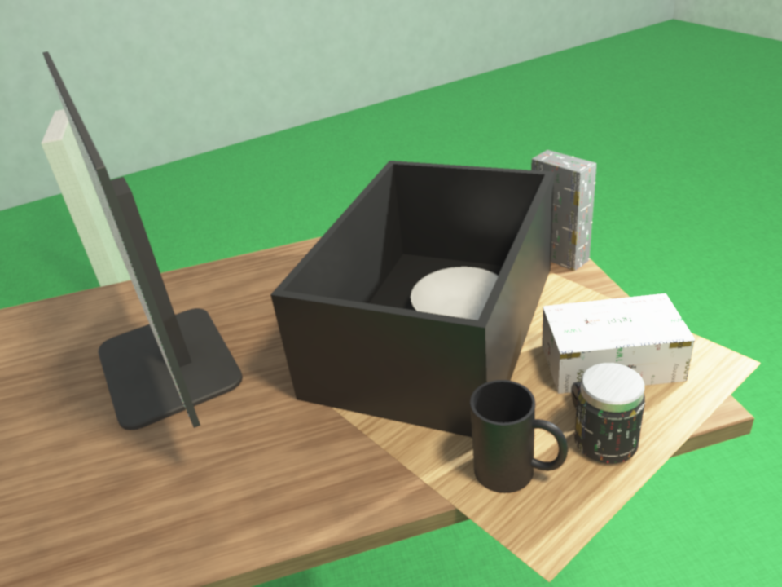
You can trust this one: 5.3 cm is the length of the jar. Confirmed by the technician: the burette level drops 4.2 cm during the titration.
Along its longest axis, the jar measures 5.3 cm.
